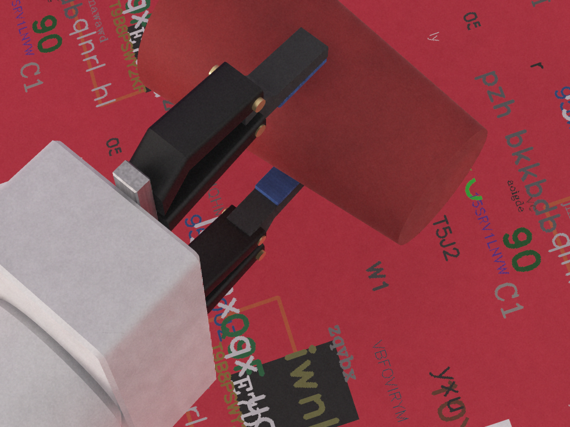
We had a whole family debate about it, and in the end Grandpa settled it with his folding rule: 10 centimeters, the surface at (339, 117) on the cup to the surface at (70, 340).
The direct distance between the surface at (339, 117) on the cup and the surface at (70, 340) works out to 10 centimeters.
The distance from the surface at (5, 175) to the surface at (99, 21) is 8 centimeters.
